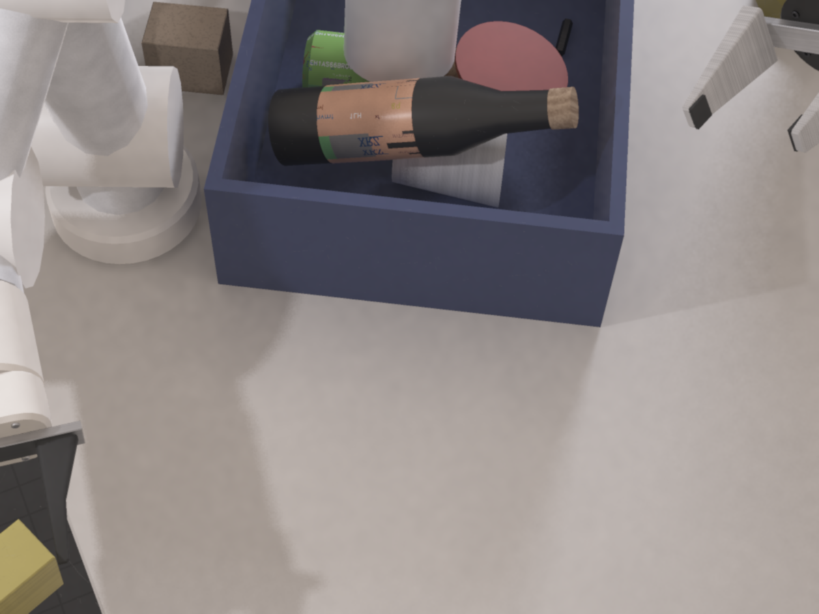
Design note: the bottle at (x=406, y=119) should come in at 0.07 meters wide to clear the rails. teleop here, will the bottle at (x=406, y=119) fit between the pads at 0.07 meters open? yes
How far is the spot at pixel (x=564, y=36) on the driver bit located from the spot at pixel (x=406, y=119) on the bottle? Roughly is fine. 0.27 meters
